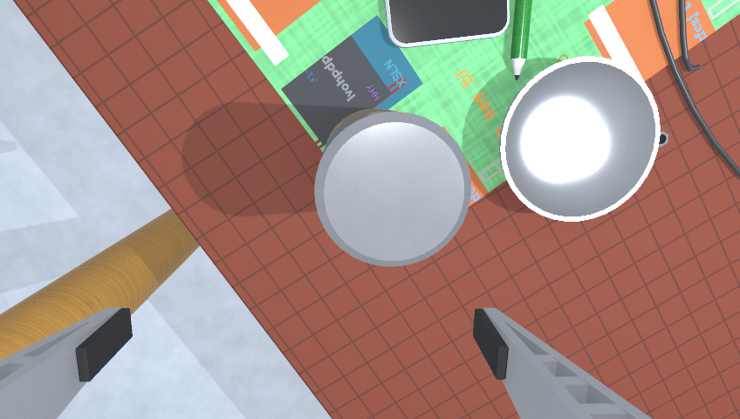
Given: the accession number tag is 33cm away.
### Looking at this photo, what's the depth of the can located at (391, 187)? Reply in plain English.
Depth: 18.4cm.

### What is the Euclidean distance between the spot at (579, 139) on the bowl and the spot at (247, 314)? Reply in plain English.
89.6cm or so.

